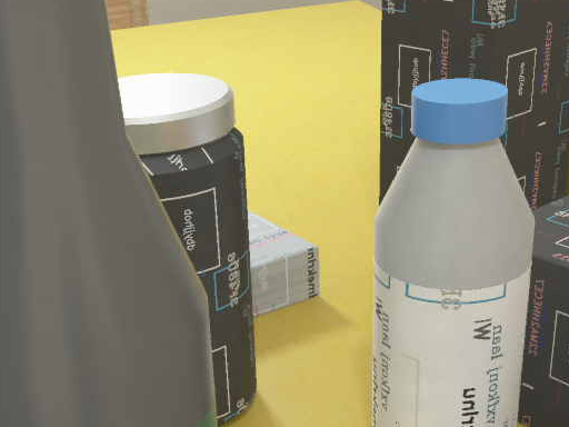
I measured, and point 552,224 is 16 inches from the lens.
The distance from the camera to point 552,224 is 16 inches.
